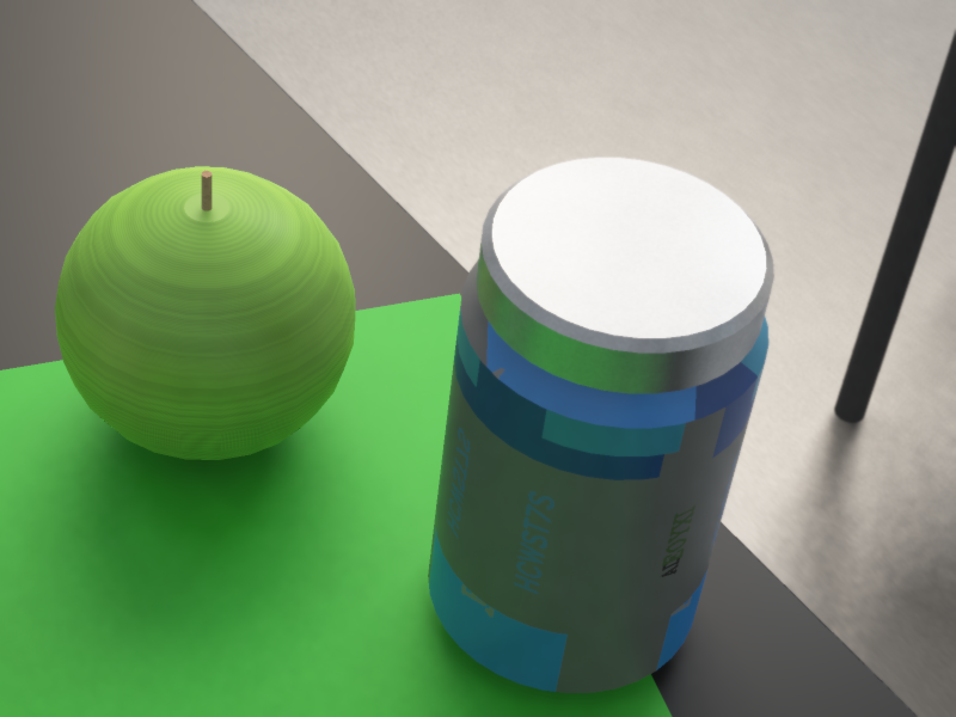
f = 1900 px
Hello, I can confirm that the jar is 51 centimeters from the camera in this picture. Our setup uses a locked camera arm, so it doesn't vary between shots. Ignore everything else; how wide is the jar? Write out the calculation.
Depth ≈ 51.0 cm (as stated)
Endpoints: (448, 407), (741, 444)
Apparent span = √((741 − 448)² + (444 − 407)²) = 295 px
Actual span = depth × apparent span / focal length = 51.0 × 295 / 1900 = 7.9 cm
